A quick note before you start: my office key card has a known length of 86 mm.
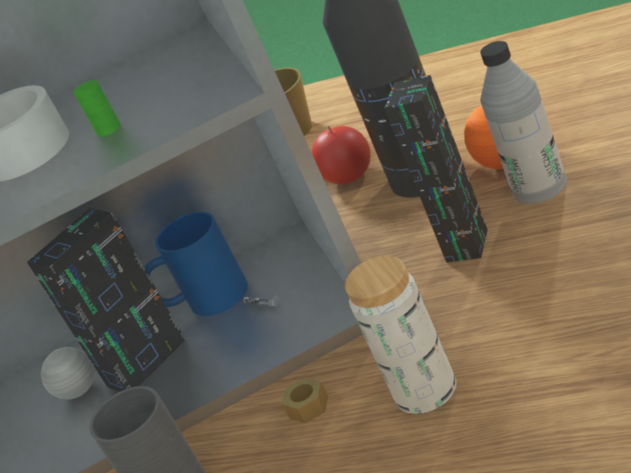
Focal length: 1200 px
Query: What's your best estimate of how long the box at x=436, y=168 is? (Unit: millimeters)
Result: Looks like 210 mm.
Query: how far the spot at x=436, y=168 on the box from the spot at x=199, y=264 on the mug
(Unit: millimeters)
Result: Looks like 287 mm.
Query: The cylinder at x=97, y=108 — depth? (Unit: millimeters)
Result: Approximately 1136 mm.
